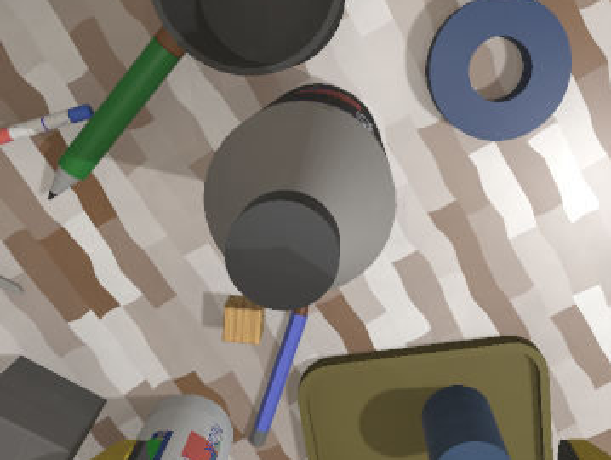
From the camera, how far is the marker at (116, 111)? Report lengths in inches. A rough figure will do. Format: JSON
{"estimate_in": 14}
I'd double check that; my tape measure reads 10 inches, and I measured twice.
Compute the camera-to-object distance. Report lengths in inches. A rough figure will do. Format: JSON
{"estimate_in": 10}
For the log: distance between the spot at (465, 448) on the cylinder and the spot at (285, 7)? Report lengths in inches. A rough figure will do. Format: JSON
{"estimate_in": 7}
